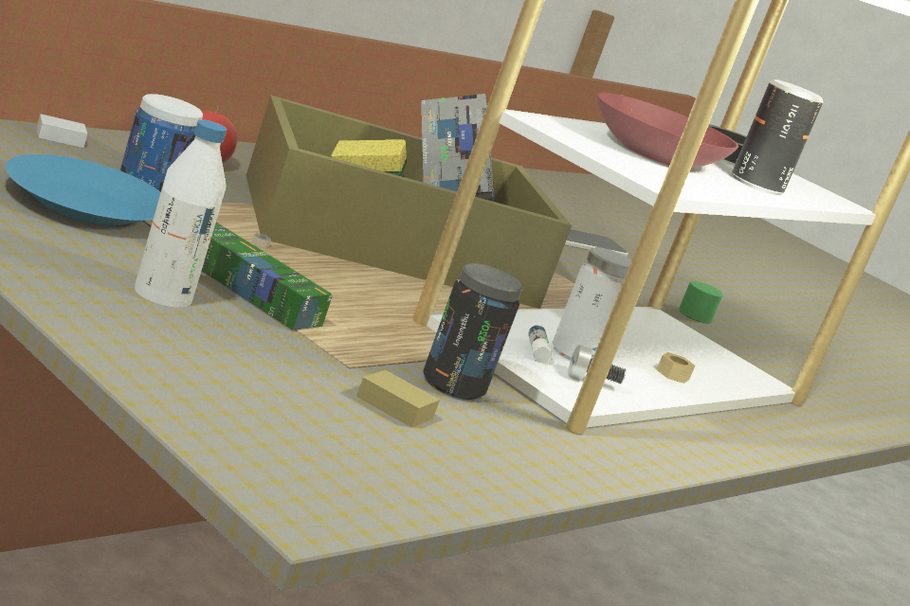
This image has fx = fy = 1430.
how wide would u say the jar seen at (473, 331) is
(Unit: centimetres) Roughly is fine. 7 cm or so.
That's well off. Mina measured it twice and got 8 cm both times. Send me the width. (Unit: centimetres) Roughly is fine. It's 8 cm.
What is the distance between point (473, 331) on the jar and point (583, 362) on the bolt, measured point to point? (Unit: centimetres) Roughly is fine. I get 22 cm.
